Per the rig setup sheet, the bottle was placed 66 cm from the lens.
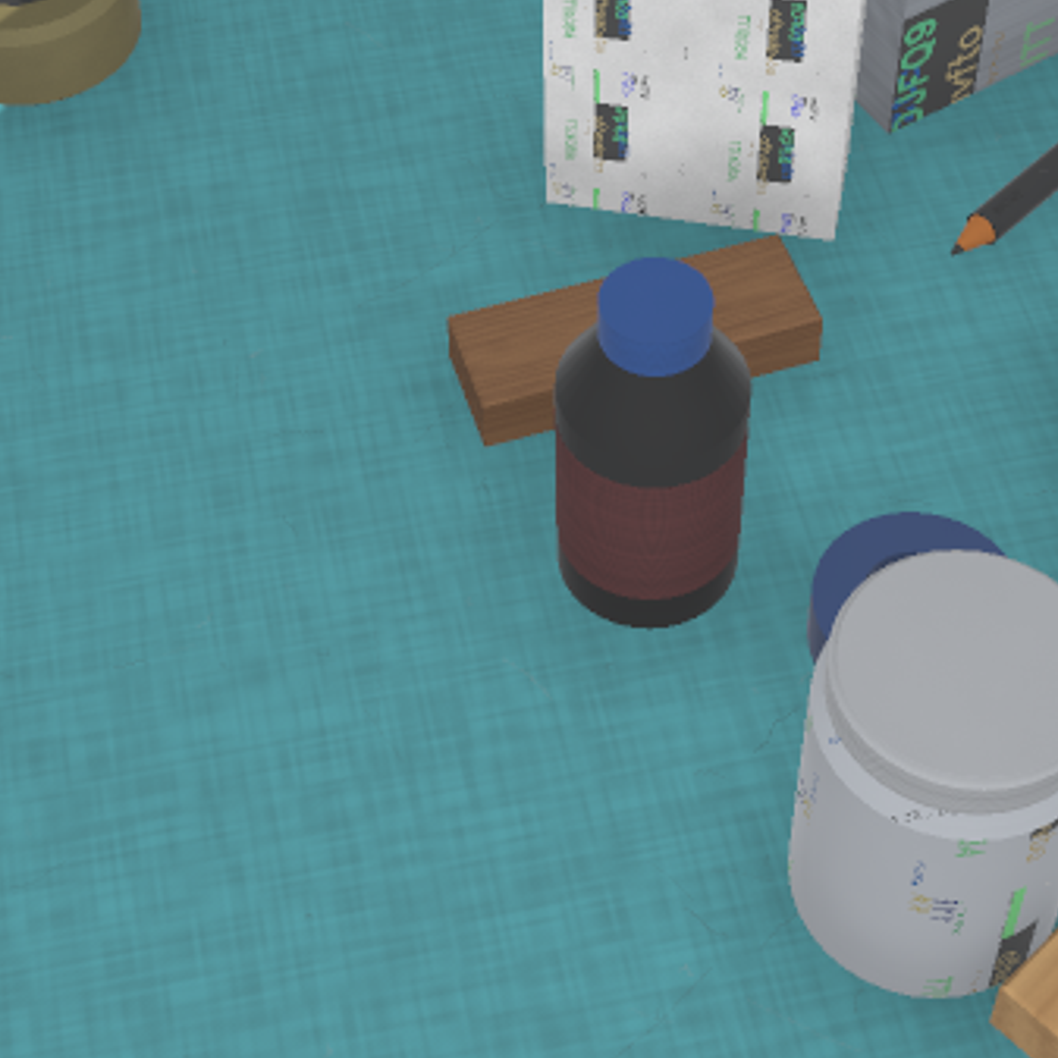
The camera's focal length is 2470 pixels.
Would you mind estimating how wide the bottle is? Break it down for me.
Depth = 66.0 cm, as given
Endpoints: (557, 442), (745, 442)
Size in pixels = 745 - 557 = 188 px
Actual size = depth · size in pixels / focal length = 66.0 · 188 / 2470 = 5.0 cm
